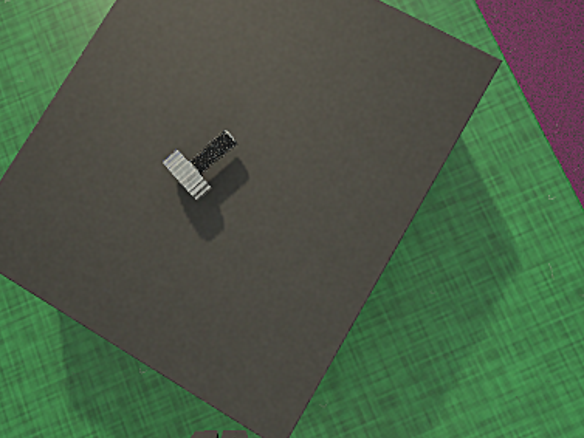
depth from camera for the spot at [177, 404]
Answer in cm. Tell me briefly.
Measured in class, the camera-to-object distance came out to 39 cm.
The spot at [177, 404] is at a depth of 39cm.
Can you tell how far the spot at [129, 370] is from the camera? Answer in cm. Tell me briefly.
The range from the camera to the spot at [129, 370] is 39.7cm.
